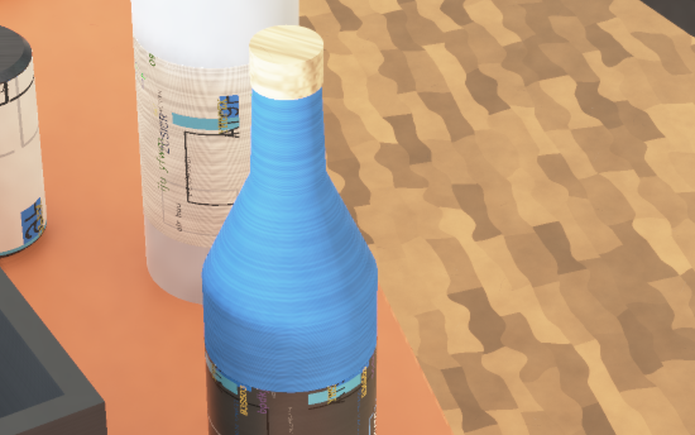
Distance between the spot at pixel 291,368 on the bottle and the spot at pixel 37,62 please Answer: 0.555 m
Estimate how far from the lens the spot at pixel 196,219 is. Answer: 1.258 m
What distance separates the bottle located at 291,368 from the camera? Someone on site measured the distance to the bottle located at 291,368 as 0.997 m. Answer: 0.997 m
